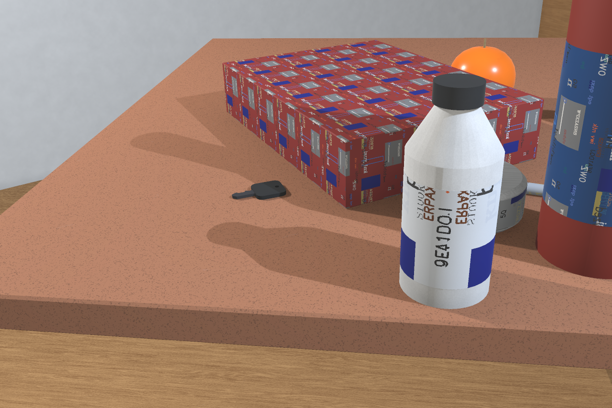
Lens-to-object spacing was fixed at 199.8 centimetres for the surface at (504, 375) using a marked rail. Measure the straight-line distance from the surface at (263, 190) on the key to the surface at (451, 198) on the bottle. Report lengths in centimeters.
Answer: approx. 26.9 centimetres
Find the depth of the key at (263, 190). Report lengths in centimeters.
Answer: approx. 66.2 centimetres
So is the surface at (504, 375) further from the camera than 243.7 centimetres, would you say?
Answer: no
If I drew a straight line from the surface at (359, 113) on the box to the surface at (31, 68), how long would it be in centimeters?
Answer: approx. 301.3 centimetres
